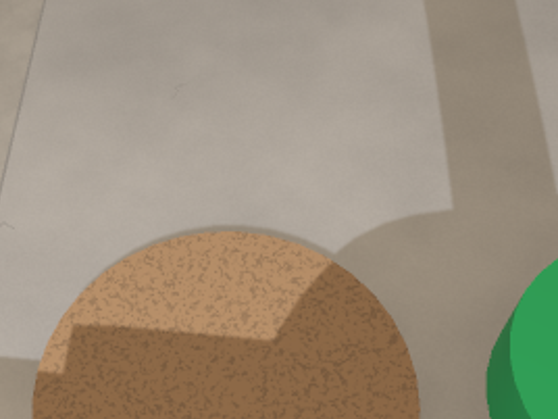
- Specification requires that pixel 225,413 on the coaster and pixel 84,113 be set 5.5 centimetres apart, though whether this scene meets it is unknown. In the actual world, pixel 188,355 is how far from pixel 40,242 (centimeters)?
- Around 5.6 centimetres
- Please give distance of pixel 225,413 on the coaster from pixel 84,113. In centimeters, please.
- Around 10.8 centimetres
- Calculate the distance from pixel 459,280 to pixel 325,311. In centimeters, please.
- Around 3.4 centimetres
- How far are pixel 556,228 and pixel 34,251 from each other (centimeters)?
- Around 13.3 centimetres
